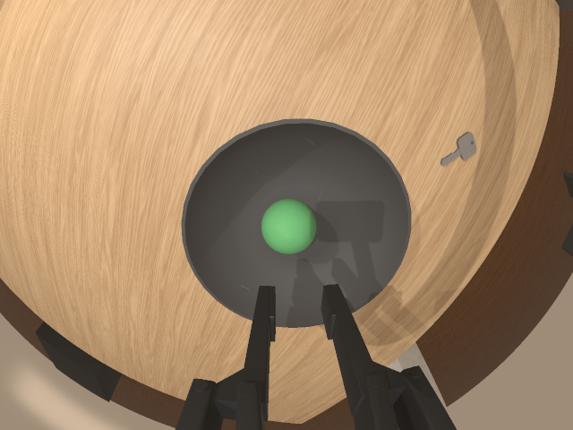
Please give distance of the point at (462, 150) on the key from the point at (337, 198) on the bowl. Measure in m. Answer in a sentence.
My estimate is 0.141 metres.
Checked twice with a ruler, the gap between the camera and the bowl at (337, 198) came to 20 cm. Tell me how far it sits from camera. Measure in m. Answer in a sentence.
That's 0.2 metres.
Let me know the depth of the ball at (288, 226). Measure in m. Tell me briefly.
Depth: 0.163 metres.
